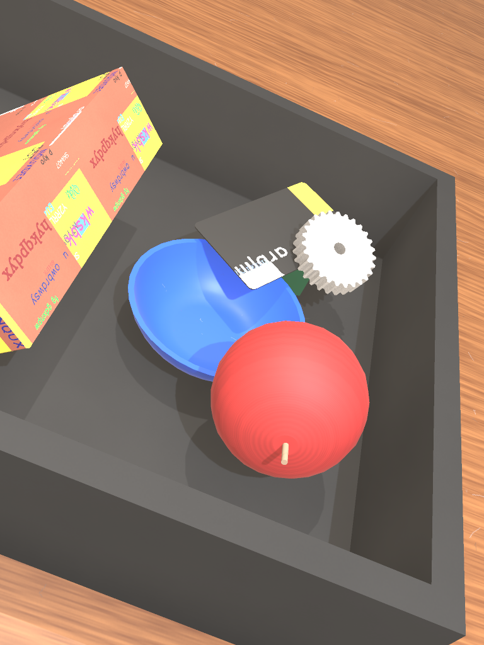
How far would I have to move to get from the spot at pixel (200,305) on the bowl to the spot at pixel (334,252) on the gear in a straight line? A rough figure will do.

Roughly 3 inches in a straight line.

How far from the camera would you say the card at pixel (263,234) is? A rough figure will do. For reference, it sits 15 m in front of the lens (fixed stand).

I think there's been a mix-up: it looks like 15 inches, not 15 m.

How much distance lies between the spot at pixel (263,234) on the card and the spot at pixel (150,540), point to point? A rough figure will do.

My estimate is 8 inches.

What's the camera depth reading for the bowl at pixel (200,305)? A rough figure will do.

It's roughly 15 inches from the lens.

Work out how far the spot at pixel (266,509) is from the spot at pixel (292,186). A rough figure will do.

Estimated: 8 inches.

